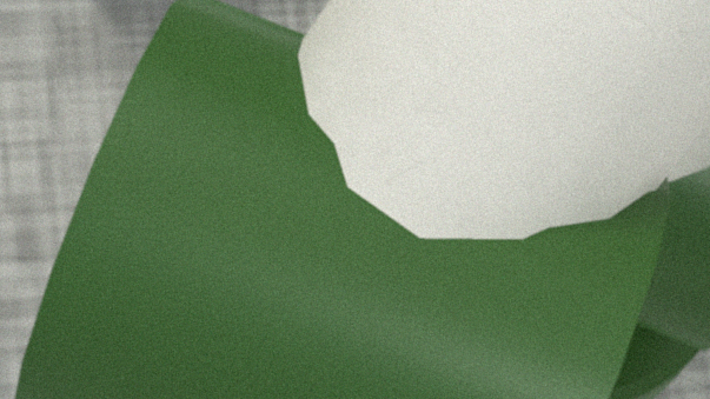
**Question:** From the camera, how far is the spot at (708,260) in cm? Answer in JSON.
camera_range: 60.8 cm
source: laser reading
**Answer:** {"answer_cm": 60.8}

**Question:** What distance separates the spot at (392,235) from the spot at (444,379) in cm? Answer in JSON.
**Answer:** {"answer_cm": 2.7}

